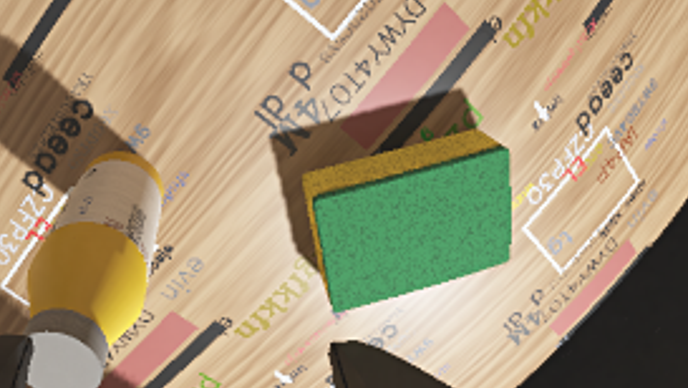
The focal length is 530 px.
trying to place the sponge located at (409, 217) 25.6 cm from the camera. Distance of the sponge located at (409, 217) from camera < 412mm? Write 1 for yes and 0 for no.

1

